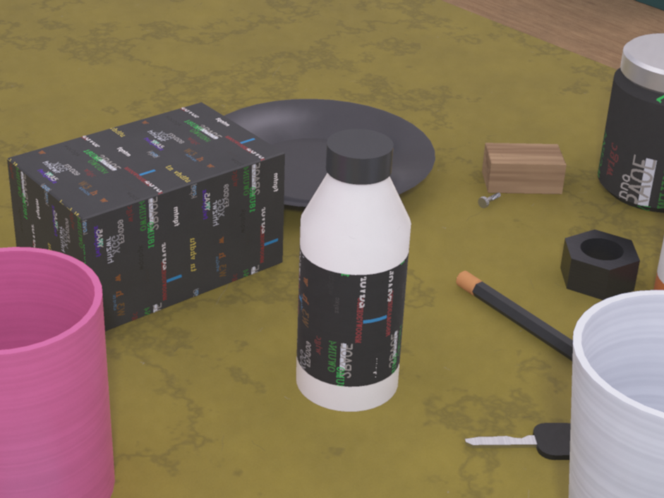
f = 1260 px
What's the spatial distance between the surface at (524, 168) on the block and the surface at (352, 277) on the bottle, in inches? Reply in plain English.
Approximately 10.3 inches.
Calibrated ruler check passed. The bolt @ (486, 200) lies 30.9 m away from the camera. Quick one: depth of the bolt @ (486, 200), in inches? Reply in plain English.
That 30.9 m doesn't fit this picture. I'd estimate 30.9 inches.
